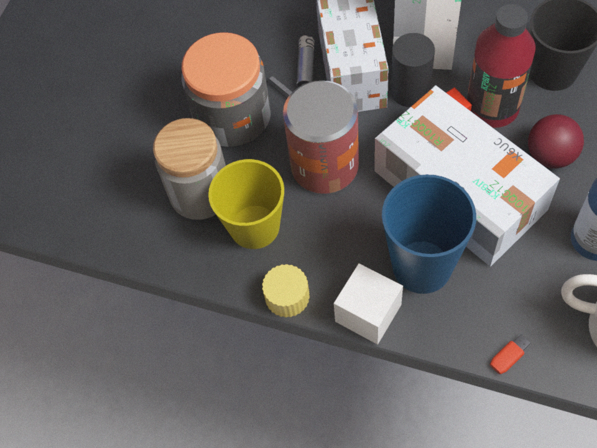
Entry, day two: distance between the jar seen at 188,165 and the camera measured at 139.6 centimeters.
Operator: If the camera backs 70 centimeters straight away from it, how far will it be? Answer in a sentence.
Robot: That would be 209.6 centimeters.
